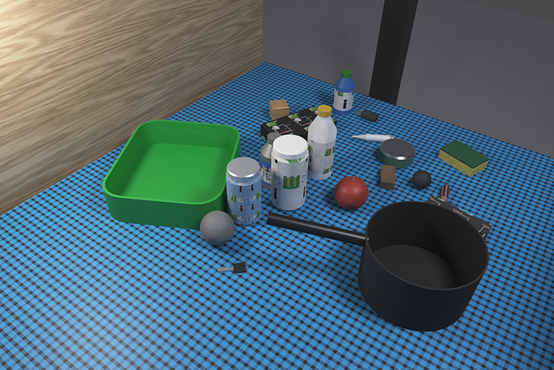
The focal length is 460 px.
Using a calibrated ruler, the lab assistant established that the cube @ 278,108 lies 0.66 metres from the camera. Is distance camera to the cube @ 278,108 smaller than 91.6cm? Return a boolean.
True
